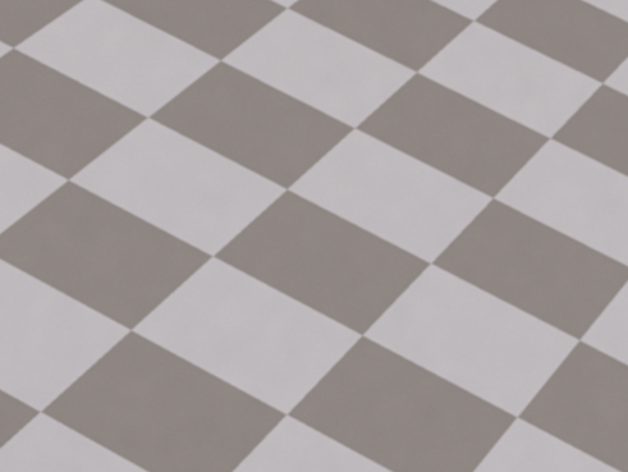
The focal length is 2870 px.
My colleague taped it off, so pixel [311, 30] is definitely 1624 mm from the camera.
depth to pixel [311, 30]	1624 mm
